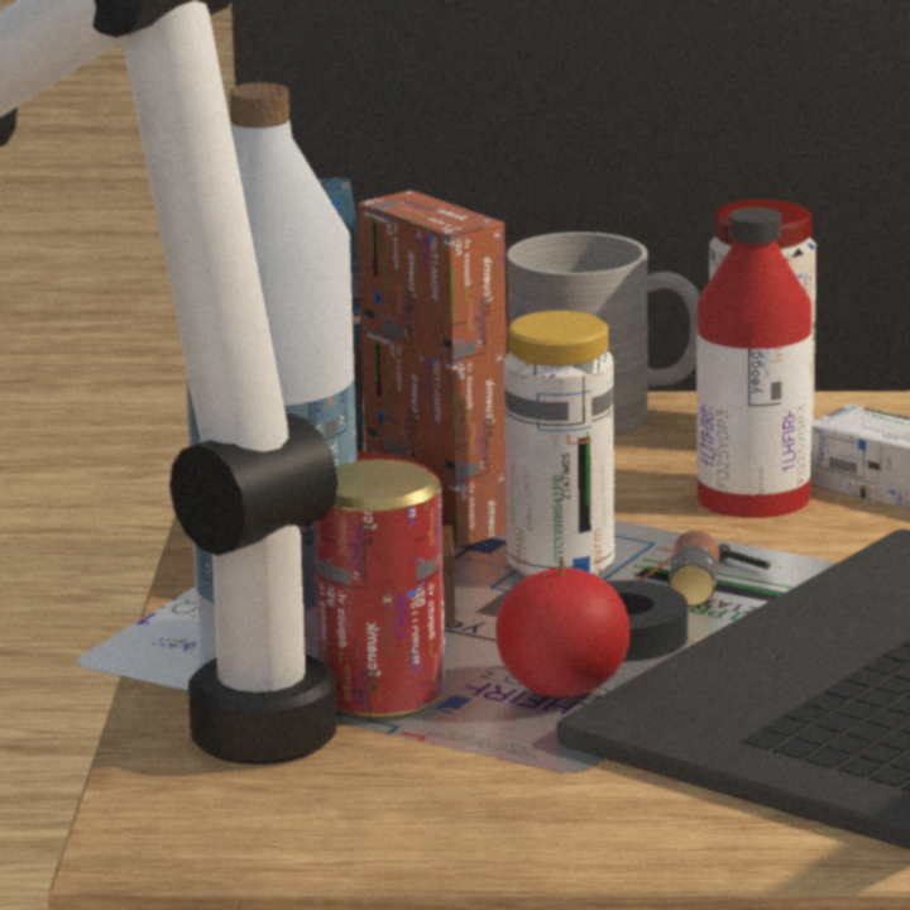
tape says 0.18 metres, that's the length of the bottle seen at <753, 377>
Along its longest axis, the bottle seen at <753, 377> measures 0.18 metres.
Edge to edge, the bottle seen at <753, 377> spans 0.07 metres.
